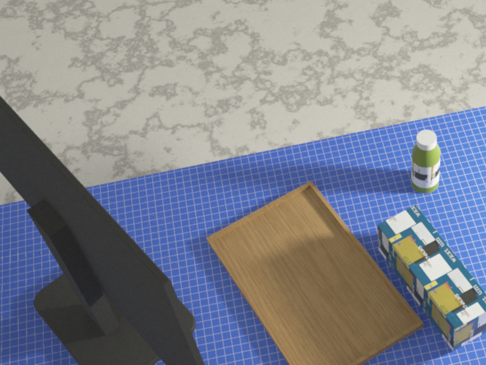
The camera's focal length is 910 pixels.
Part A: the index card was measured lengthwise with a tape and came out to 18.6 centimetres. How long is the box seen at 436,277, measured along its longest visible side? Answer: 21.1 centimetres
